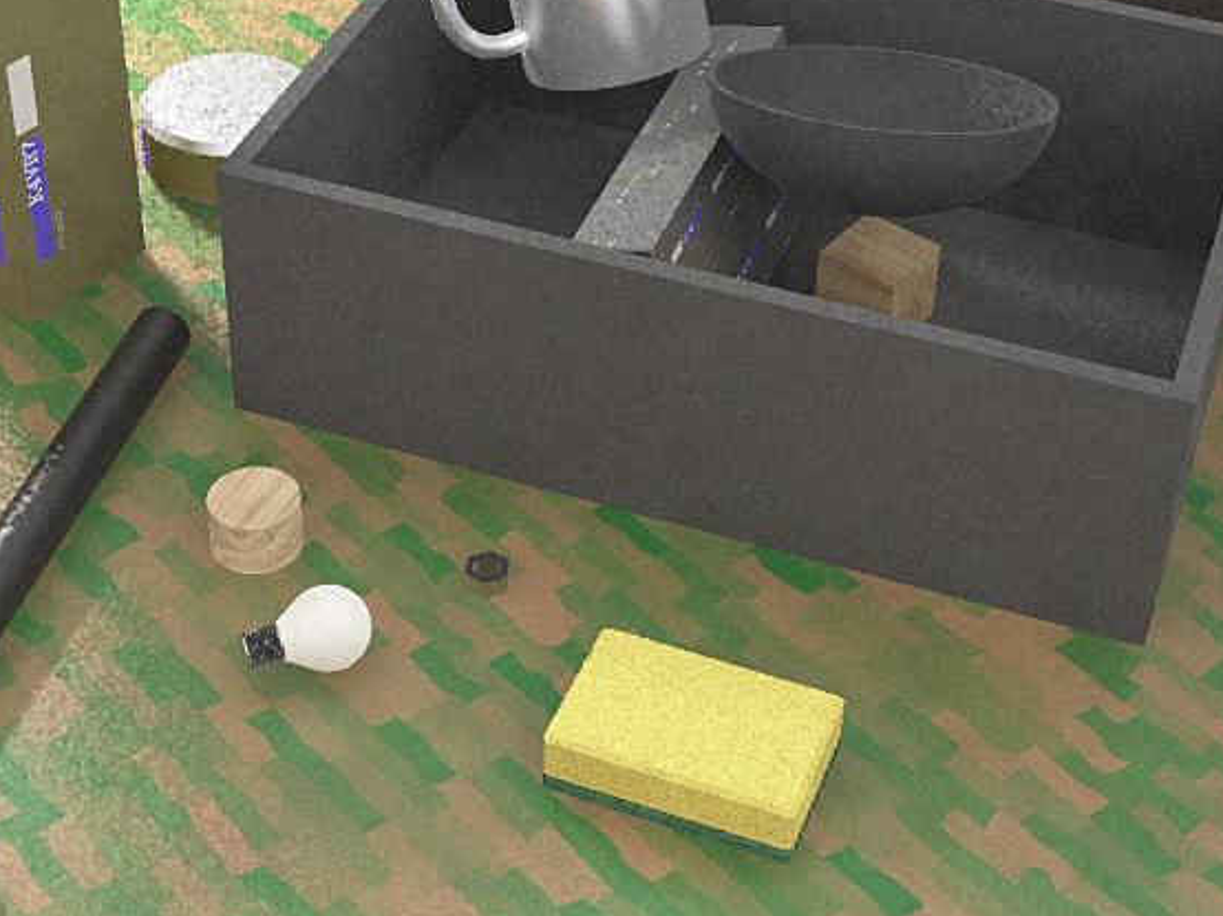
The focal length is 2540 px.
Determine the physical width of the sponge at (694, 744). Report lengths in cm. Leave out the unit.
6.2
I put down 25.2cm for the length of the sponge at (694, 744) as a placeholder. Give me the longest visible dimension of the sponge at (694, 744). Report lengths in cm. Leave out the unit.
9.4
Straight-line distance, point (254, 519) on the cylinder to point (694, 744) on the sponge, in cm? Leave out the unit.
20
